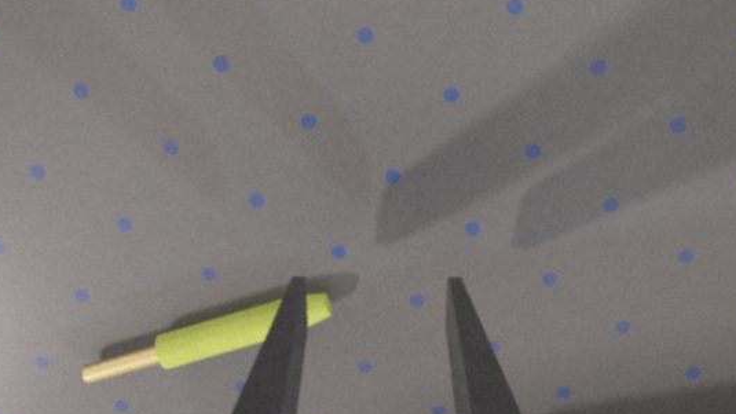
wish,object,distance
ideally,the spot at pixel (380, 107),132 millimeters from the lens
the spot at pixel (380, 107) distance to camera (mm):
143
